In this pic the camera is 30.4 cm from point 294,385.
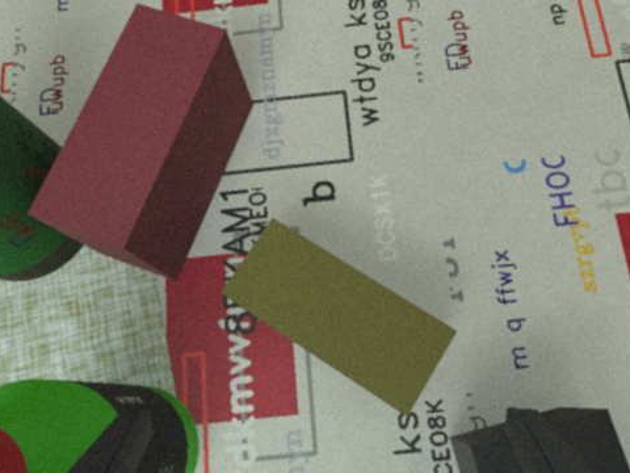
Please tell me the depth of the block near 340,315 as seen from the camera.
27 cm
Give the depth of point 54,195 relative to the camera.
26.2 cm
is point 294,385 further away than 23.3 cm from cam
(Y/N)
Y
